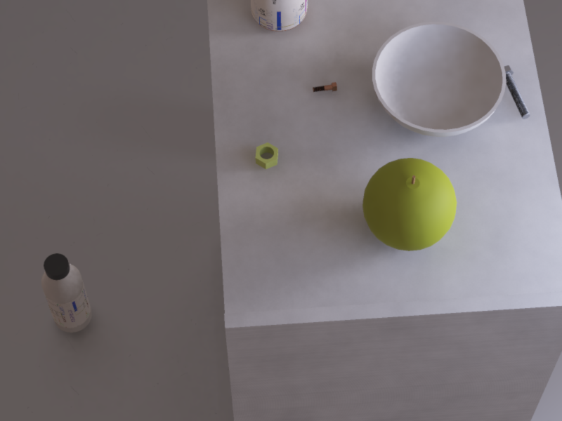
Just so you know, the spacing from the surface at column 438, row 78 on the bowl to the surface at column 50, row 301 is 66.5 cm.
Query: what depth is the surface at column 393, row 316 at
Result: 116.1 cm from the camera.
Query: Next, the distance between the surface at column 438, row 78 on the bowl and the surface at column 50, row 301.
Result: 66.5 cm, going by the figure you gave.
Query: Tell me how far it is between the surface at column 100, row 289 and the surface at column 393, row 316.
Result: I get 74.2 cm.
